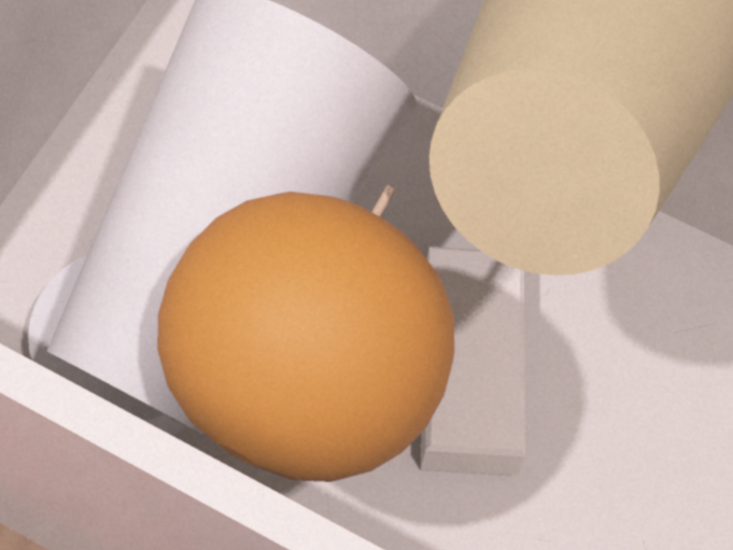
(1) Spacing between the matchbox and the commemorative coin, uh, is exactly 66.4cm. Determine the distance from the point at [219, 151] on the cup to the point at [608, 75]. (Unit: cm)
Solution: That's roughly 11.6cm.
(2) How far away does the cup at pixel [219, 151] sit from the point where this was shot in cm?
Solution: Approximately 45.9cm.
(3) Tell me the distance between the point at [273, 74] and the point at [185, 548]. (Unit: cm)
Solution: approx 12.2cm
